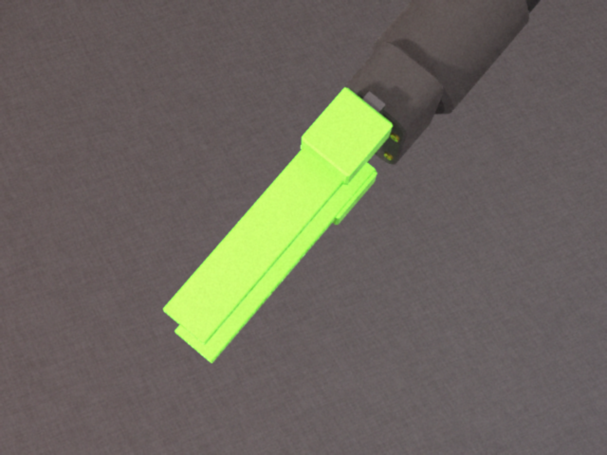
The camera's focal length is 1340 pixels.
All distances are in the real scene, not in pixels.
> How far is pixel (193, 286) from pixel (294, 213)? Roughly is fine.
Approx. 5 cm.
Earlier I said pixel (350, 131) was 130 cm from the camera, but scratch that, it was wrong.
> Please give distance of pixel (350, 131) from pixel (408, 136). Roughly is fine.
Approx. 4 cm.
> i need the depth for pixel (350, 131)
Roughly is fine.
Approx. 58 cm.
